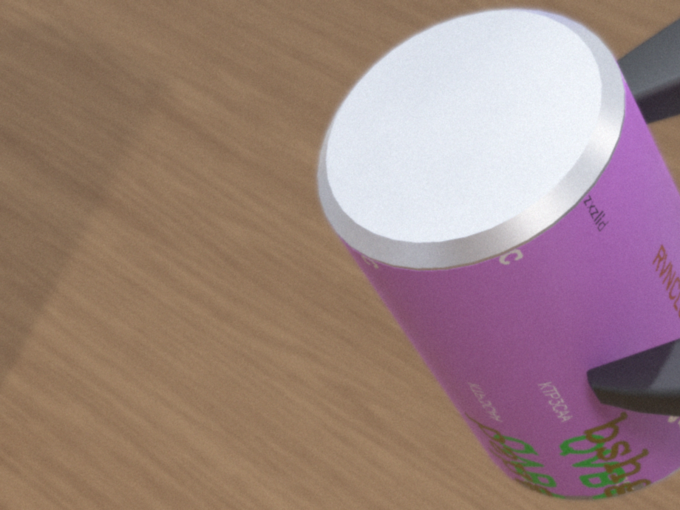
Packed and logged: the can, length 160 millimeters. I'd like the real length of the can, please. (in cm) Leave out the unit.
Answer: 16
